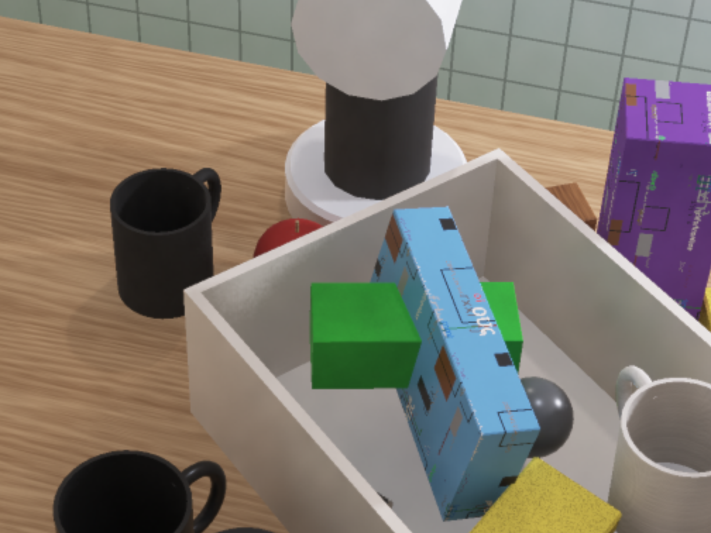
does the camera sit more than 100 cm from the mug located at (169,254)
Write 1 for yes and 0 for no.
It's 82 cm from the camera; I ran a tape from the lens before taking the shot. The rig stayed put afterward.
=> 0.
